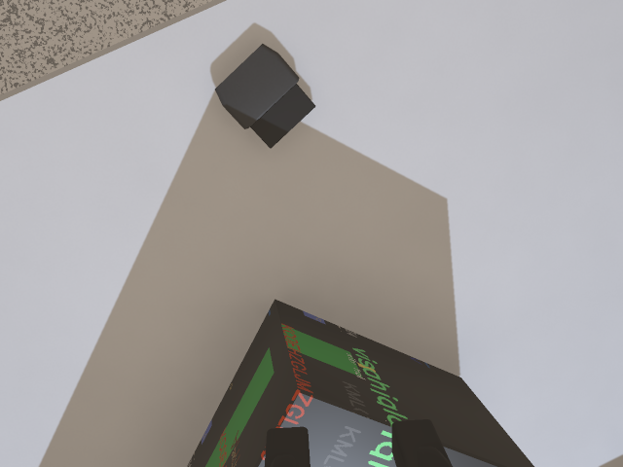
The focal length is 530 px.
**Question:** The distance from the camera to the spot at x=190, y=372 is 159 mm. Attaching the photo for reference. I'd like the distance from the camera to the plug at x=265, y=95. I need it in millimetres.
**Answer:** 137

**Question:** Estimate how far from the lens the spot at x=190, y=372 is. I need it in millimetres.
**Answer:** 159

